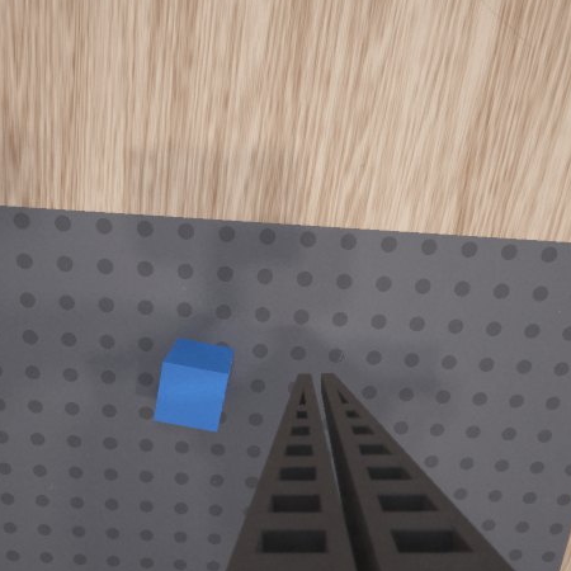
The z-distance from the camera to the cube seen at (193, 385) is 0.17 metres.
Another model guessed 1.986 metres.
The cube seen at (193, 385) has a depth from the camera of 0.17 metres.
